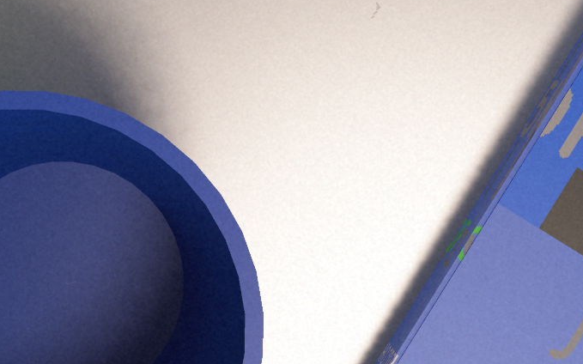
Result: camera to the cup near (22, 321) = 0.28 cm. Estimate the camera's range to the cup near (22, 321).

About 42.4 cm, going by the photo. Is 0.28 cm a typo?

